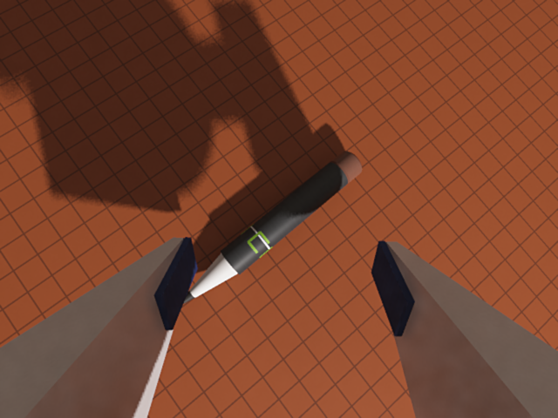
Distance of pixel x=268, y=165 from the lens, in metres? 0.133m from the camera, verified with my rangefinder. 0.133m.
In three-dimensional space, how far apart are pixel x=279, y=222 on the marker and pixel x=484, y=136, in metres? 0.12m.
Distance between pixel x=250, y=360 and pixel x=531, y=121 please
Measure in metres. 0.189m.
